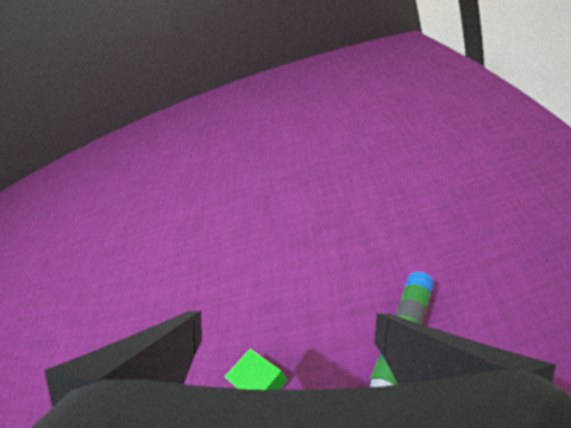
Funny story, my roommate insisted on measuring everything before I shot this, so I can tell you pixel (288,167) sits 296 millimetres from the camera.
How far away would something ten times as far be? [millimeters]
2960
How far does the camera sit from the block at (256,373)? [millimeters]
151
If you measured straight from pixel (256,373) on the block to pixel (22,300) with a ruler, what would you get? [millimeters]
283
